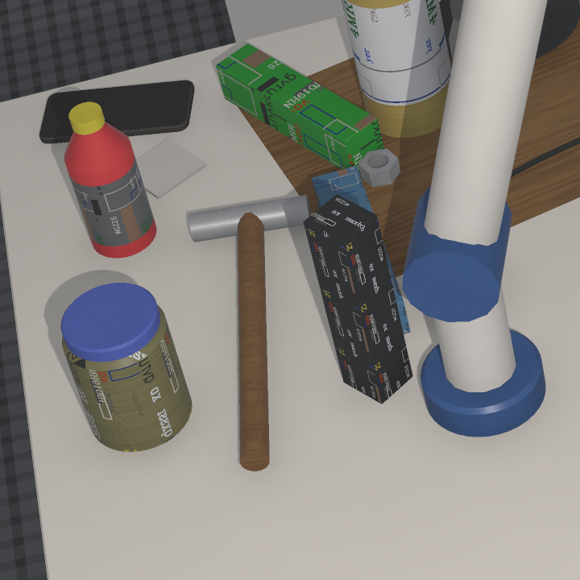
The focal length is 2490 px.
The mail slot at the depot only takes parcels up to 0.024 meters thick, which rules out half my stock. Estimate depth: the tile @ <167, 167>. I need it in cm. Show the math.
Physical span: about 5.3 cm
Edge pixels: (143, 181), (187, 151)
Span in pixels = sqrt((187 - 143)^2 + (181 - 151)^2) = 53 px
Distance = focal length * physical span / span in pixels = 2490 * 5.3 / 53 = 249.0 cm
